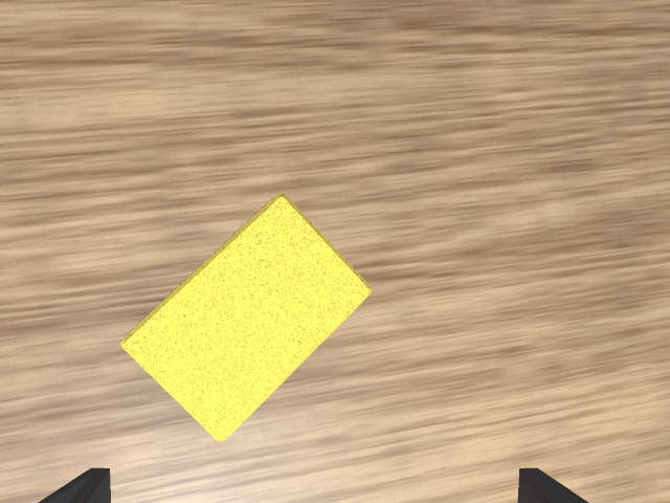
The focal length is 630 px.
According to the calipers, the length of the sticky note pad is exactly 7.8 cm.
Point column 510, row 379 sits 35.9 cm from the camera.
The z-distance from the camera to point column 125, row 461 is 31.3 cm.
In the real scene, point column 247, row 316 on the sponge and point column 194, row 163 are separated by 8.6 cm, point to point.
